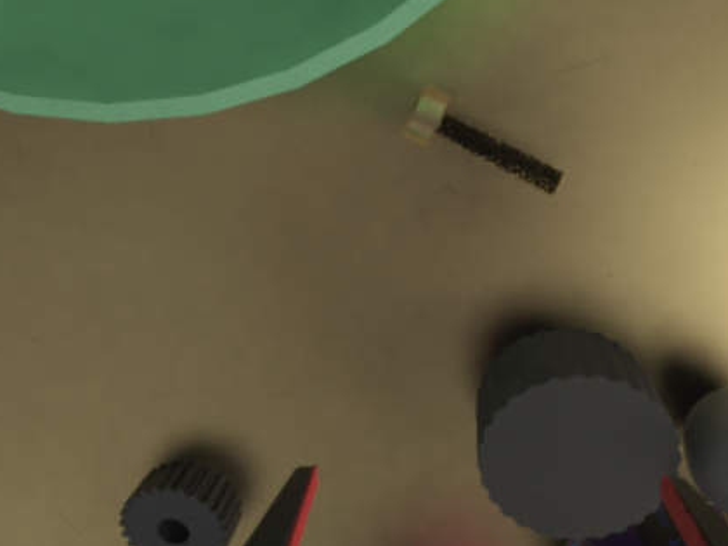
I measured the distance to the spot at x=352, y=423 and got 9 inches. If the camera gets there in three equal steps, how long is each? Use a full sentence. That would be 3 inches.
